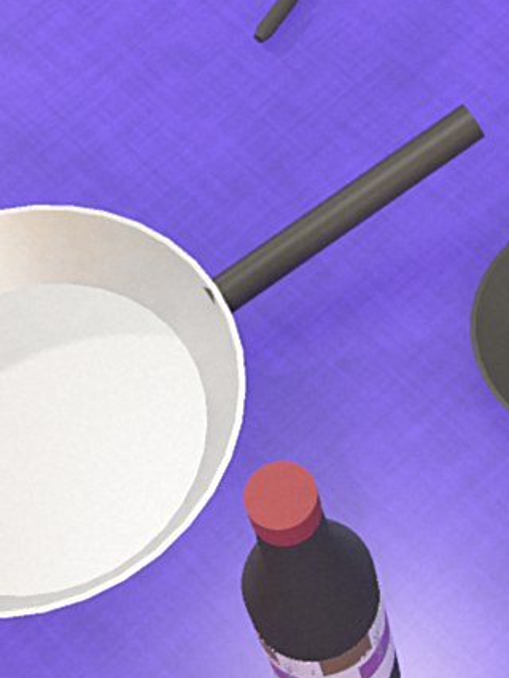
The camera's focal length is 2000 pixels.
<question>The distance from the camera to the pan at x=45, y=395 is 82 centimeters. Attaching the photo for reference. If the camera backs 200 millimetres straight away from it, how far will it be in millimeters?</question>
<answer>1020 millimetres</answer>
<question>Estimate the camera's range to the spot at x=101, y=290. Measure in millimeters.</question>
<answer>840 millimetres</answer>
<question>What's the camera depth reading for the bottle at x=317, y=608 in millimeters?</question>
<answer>638 millimetres</answer>
